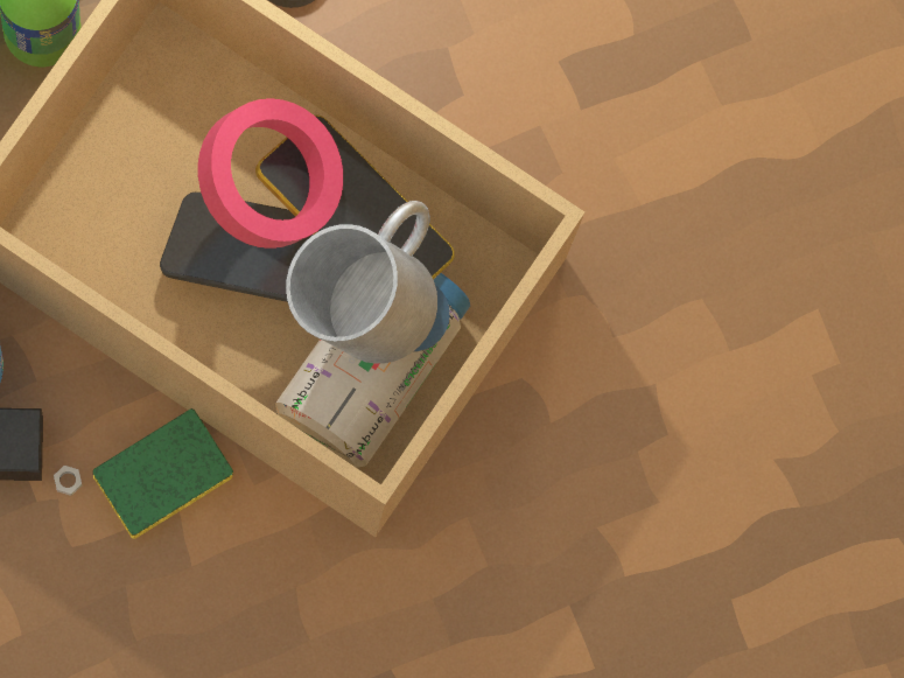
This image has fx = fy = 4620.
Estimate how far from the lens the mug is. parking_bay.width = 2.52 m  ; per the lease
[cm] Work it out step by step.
Actual size ≈ 10.5 cm
Endpoints: (287, 292), (431, 279)
Apparent size = √((431 - 287)² + (292 - 279)²) = 145 px
Distance = focal length × actual size / apparent size = 4620 × 10.5 / 145 = 334.6 cm
